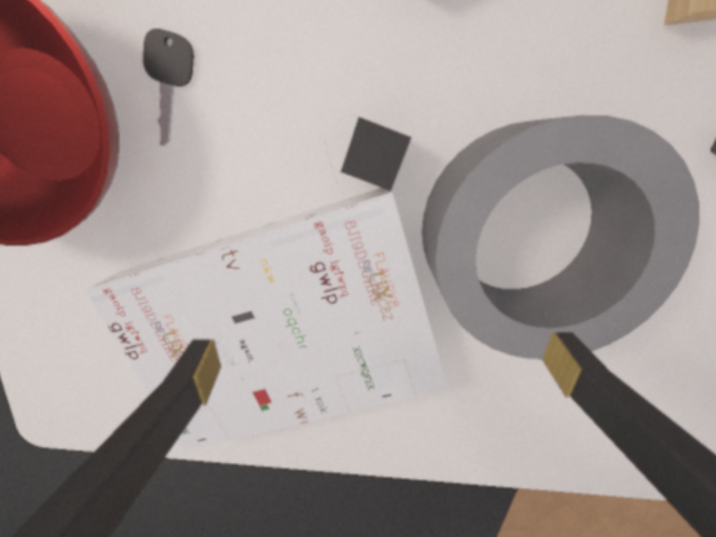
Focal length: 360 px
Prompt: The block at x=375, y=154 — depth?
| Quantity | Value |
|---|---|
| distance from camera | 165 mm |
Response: 165 mm

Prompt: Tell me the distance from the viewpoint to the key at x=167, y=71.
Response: 176 mm

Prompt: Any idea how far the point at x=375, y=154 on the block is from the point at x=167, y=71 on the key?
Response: 110 mm

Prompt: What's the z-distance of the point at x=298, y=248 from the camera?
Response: 178 mm

